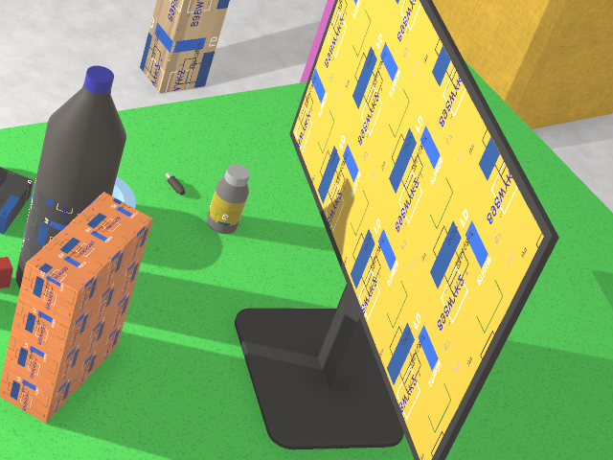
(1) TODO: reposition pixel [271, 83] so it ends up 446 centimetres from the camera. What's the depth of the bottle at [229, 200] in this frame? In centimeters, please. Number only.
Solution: 194
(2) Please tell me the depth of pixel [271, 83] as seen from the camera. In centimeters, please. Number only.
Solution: 378
